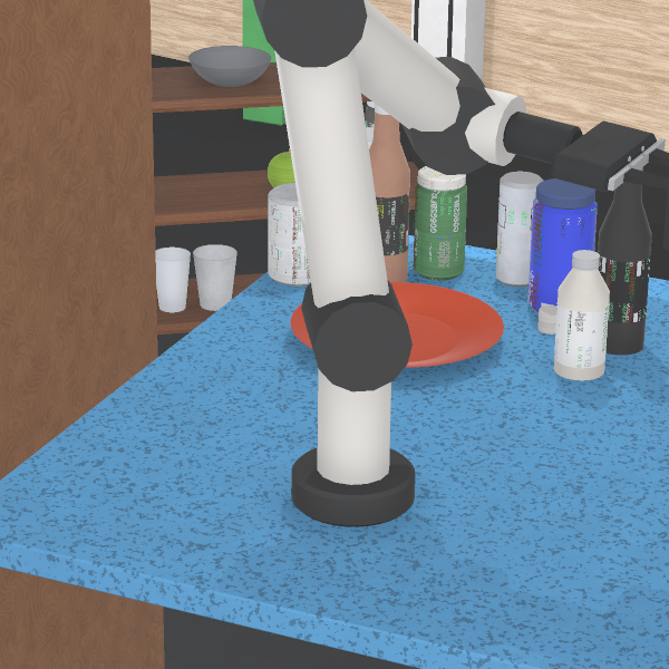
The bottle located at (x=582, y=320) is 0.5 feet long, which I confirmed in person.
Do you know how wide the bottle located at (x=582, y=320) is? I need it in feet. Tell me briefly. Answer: 0.2 feet wide.
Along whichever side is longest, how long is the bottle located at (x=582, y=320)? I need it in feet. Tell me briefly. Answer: Using the given value, 0.5 feet.
